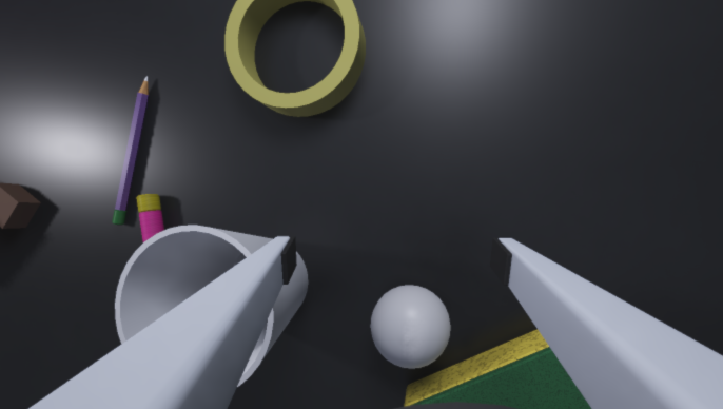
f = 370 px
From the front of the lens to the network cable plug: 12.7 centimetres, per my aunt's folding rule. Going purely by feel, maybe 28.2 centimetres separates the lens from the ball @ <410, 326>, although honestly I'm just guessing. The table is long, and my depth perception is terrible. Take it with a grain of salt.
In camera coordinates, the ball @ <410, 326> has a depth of 20.8 centimetres.
